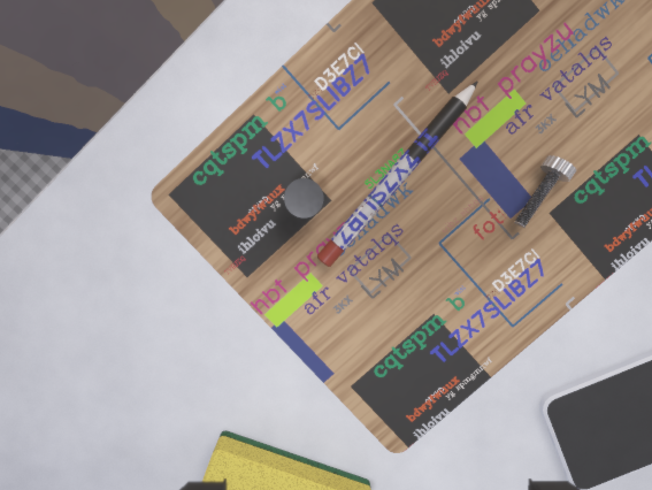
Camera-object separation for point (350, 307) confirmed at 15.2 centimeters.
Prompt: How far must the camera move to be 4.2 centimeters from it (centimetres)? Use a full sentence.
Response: Going by the figure you gave, it's 11 centimeters.

